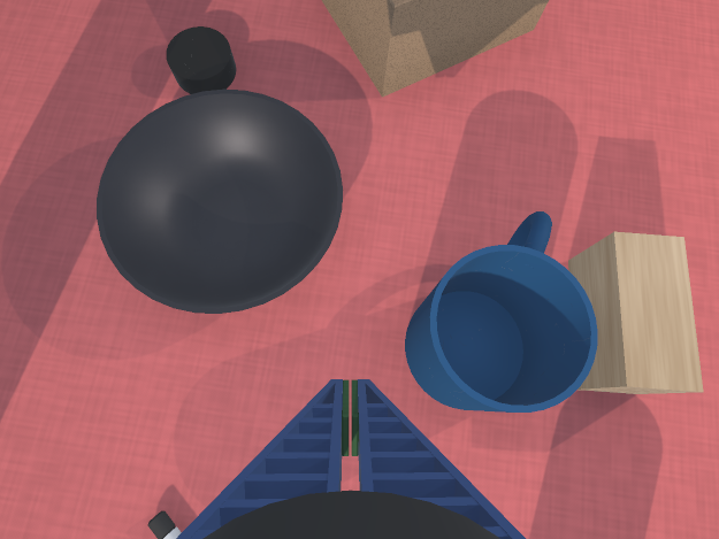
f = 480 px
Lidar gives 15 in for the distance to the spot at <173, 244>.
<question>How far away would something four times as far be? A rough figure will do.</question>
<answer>60 in</answer>
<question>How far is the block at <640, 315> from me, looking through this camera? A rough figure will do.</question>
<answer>12 in</answer>
